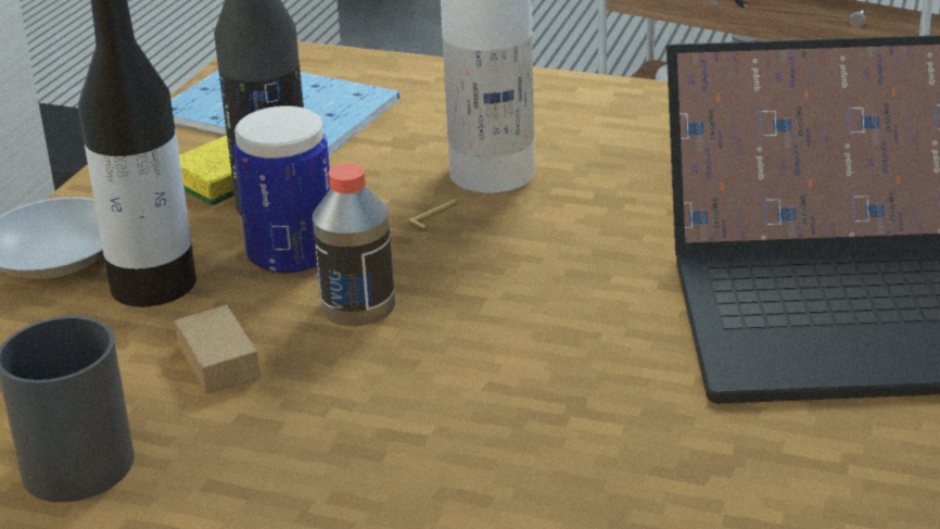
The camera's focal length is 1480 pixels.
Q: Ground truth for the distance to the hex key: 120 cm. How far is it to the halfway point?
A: 60 cm
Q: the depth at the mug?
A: roughly 87.3 cm
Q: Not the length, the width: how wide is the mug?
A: roughly 6.7 cm
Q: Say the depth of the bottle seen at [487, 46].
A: roughly 117.8 cm
